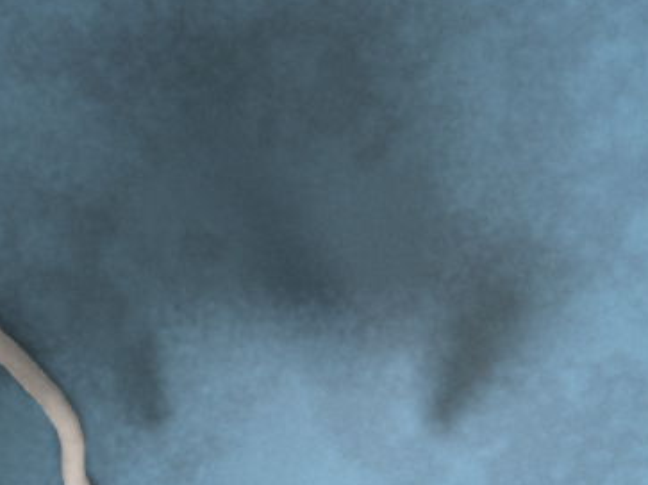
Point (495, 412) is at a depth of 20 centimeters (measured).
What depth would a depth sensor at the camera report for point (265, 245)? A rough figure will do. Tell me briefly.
Depth: 18 centimeters.
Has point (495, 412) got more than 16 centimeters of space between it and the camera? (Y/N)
Y.
